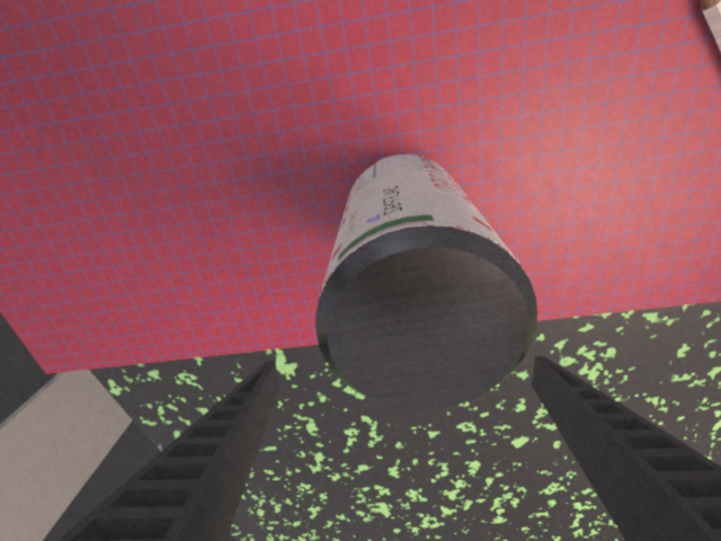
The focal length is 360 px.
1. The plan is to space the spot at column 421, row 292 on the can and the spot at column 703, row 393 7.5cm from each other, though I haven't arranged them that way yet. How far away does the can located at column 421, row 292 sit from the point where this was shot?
9.6cm.
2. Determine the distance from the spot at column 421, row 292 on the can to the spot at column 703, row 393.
31.3cm.
